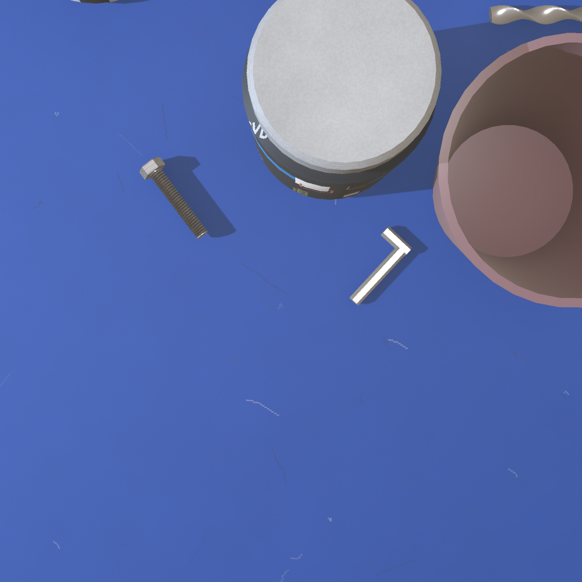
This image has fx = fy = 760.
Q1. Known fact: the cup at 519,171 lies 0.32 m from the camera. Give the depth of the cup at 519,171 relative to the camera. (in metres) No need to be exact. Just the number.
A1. 0.32

